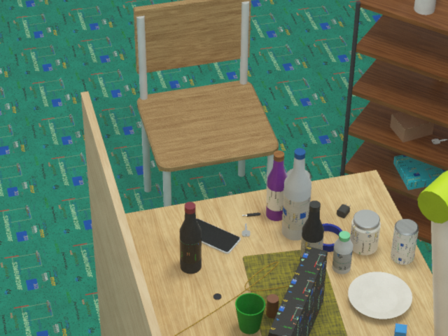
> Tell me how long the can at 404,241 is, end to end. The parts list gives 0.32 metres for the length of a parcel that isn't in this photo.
The longest visible dimension of the can at 404,241 is 0.13 metres.
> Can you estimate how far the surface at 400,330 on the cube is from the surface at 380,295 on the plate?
Measured point to point, the surface at 380,295 on the plate and the surface at 400,330 on the cube are 0.16 metres apart.
